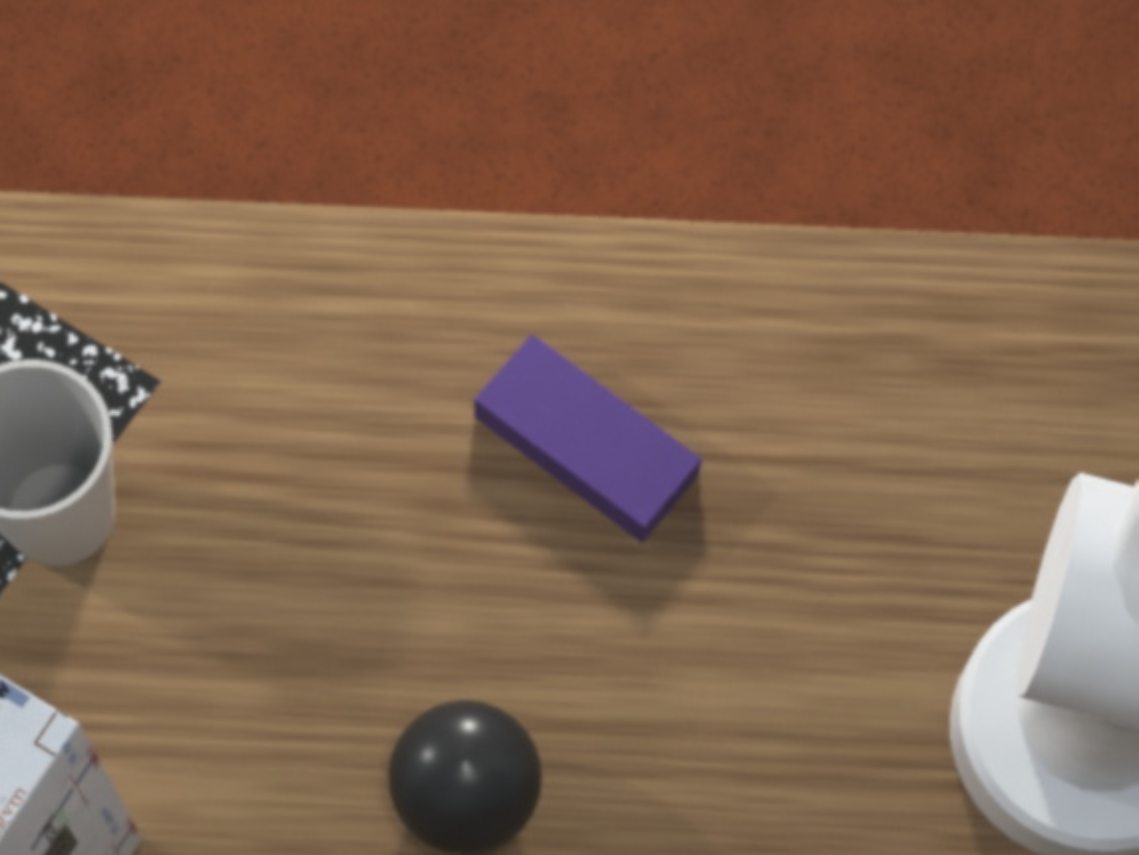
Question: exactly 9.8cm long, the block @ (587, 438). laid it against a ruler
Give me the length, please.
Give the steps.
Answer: Physical size ≈ 9.8 cm (given)
So the length is 9.8 cm.
